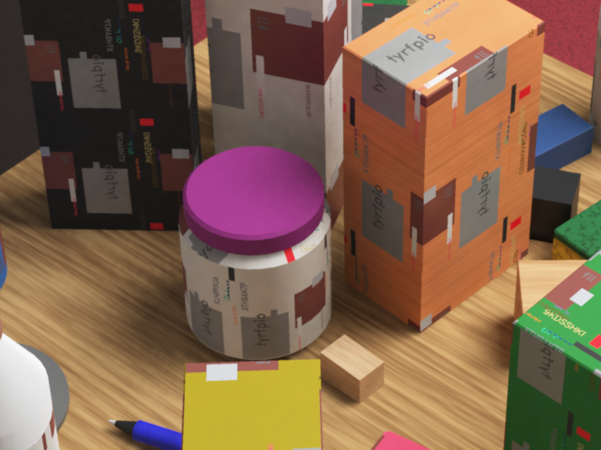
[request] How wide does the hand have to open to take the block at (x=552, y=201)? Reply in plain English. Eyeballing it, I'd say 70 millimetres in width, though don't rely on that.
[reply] About 27 millimetres.
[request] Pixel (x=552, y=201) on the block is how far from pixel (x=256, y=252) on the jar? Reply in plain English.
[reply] approx 201 millimetres
